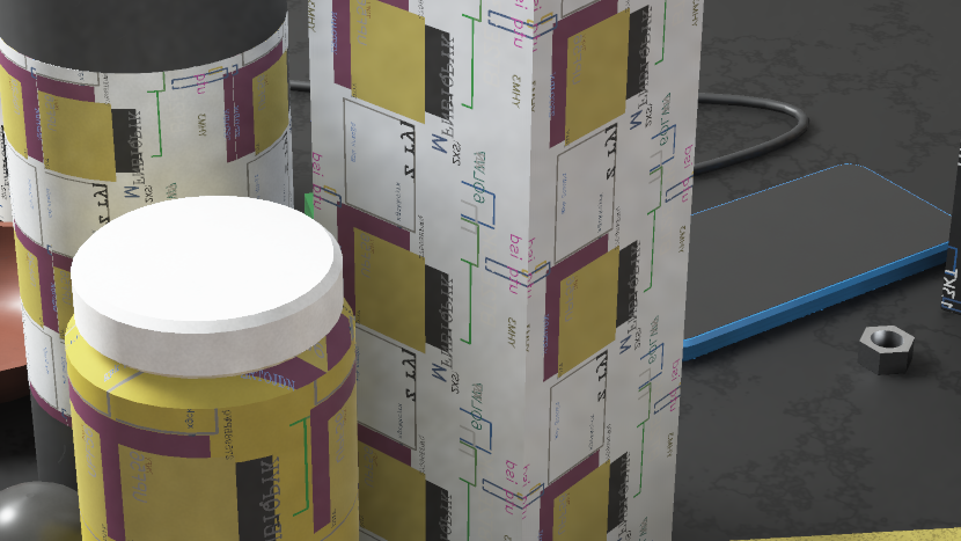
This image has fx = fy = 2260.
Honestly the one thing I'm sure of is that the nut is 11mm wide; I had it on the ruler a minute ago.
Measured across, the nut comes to 11mm.
